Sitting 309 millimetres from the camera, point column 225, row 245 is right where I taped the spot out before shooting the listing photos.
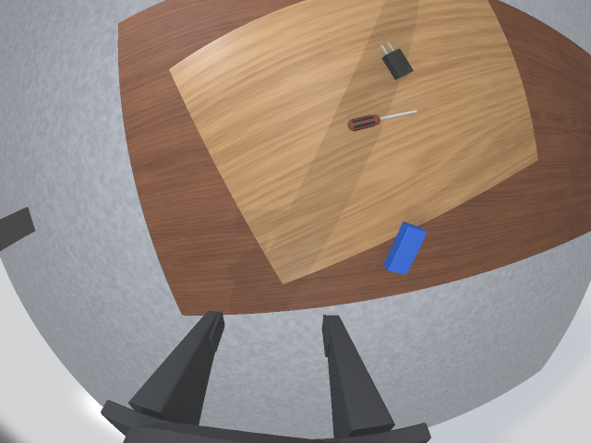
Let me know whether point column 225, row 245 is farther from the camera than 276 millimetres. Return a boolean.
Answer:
true
